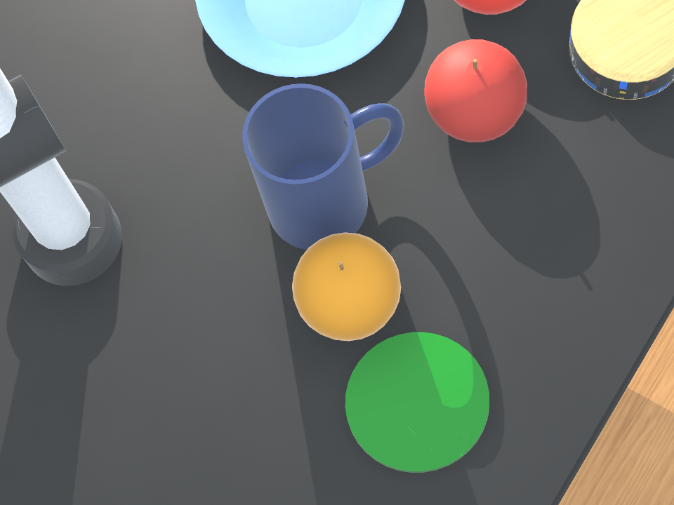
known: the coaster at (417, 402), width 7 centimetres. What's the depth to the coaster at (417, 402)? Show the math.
Real span ≈ 7.0 cm (from the question)
Opposite edges: (345, 402), (489, 402)
Span in the image = 489 − 345 = 144 px
Focal length ≈ 1510 px
Distance = focal length × real span / span in the image = 1510 × 7.0 / 144 = 73.4 cm
